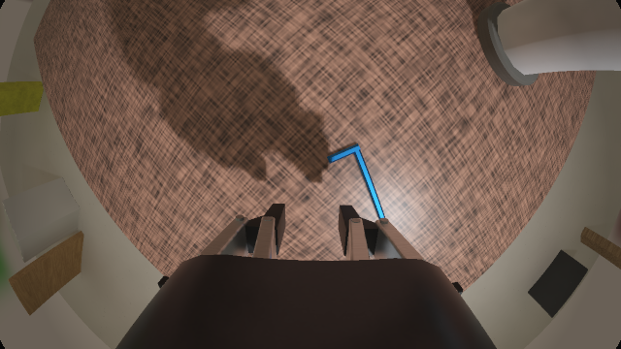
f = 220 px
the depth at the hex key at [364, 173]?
Roughly 16.6 centimeters.
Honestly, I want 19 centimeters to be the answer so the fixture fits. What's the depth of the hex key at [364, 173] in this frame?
Roughly 16.6 centimeters.
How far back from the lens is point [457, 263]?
Roughly 19.2 centimeters.
